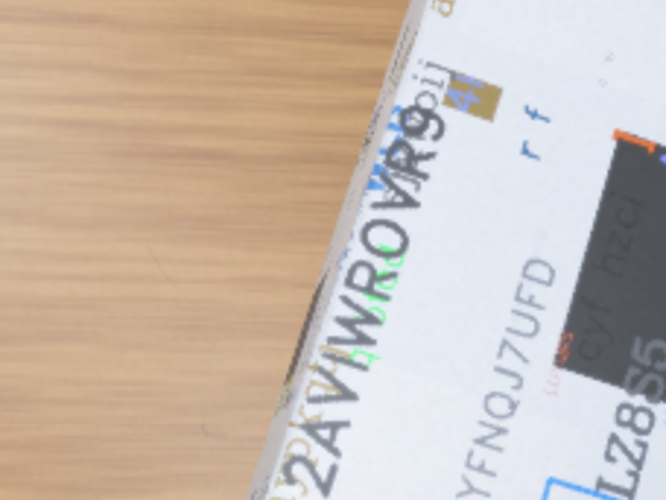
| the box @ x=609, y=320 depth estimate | 0.178 metres. |
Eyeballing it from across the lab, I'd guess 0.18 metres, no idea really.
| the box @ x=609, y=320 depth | 0.178 metres. |
